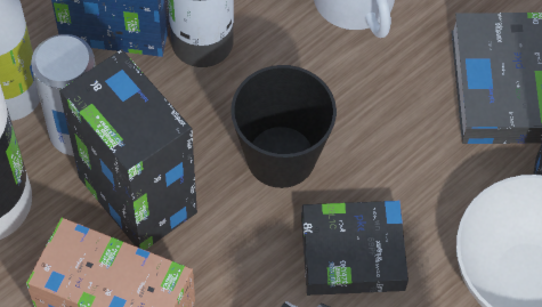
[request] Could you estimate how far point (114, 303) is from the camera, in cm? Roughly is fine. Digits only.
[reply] 116
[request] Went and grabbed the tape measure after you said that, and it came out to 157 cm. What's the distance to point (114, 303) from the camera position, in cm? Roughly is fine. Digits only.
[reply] 157
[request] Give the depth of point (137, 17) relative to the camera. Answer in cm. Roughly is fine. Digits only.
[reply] 176
